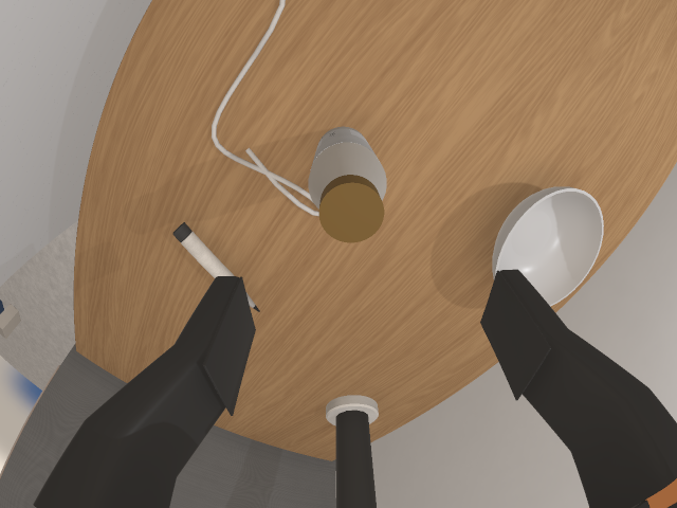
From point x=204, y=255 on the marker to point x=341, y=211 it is 0.21 m.
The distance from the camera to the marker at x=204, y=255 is 0.29 m.
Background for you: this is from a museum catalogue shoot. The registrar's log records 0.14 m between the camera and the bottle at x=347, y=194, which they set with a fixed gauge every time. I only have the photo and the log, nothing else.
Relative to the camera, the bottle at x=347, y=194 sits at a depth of 0.14 m.
